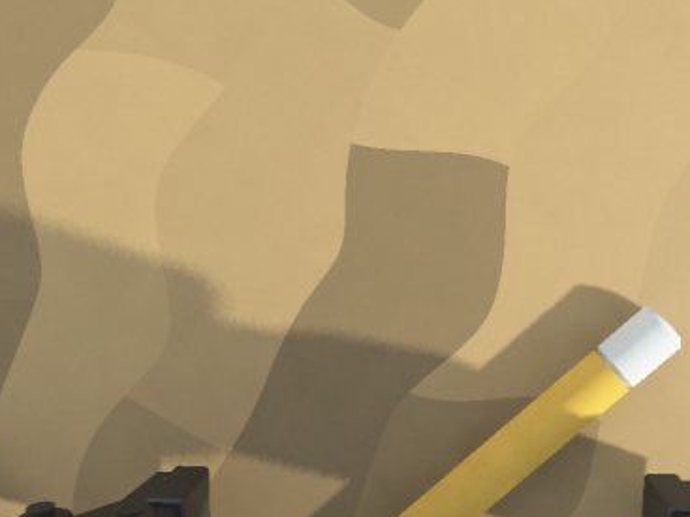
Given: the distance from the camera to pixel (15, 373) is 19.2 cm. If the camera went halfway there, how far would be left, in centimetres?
9.6
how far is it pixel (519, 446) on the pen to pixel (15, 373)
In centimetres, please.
12
